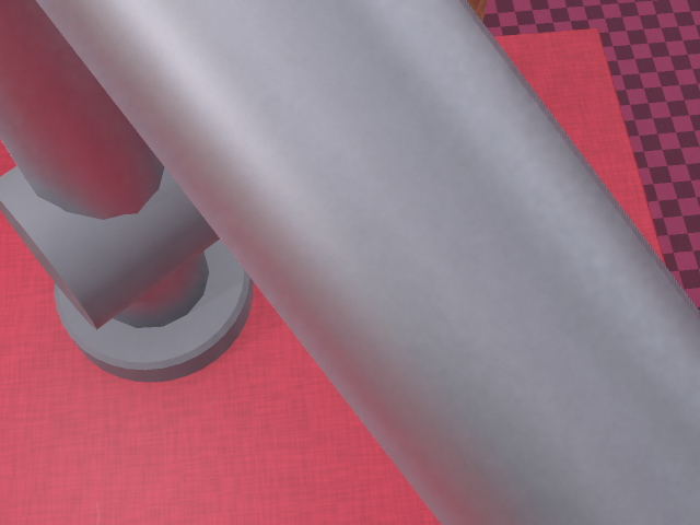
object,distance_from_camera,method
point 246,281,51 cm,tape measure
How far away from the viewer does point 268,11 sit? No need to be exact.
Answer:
14 cm
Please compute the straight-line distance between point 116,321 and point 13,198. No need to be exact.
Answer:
12 cm
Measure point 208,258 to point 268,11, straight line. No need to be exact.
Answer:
38 cm
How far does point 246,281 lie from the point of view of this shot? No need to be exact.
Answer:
51 cm
